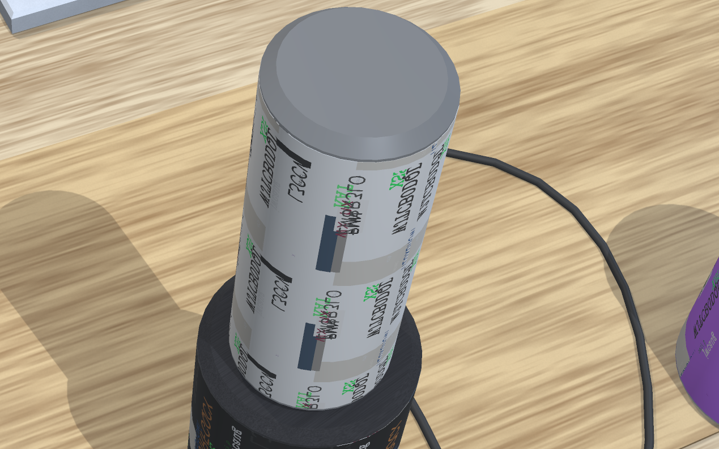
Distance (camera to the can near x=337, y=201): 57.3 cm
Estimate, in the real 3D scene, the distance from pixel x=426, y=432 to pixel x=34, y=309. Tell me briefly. It comes to 23.3 cm.
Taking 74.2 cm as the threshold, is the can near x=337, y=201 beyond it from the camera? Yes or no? no
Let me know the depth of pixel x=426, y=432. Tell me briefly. That's 91.4 cm.
